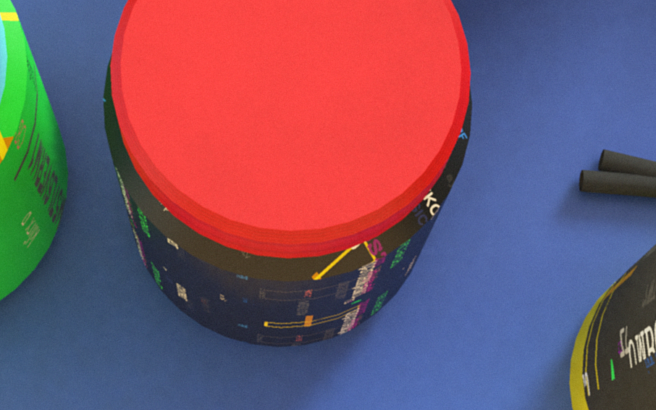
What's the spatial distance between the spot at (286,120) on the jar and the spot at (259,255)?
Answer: They're about 2.6 centimetres apart.
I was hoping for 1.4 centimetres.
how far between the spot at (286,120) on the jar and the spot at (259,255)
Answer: 2.6 centimetres
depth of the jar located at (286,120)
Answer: Its depth is about 28.1 centimetres.
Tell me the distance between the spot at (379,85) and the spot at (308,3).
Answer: I get 2 centimetres.
